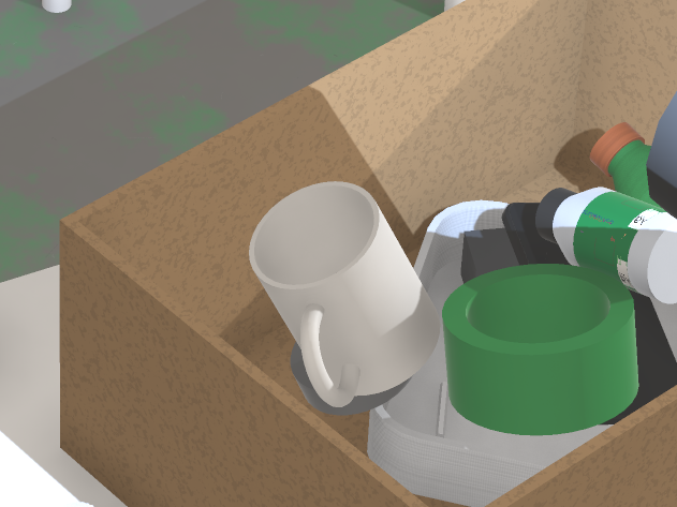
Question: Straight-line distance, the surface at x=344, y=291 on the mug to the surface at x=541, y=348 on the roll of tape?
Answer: 11 centimetres

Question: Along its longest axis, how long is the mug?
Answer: 12 centimetres

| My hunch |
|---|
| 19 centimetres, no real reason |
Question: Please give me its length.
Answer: 12 centimetres

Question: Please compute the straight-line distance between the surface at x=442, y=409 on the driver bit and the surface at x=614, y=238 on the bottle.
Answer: 17 centimetres

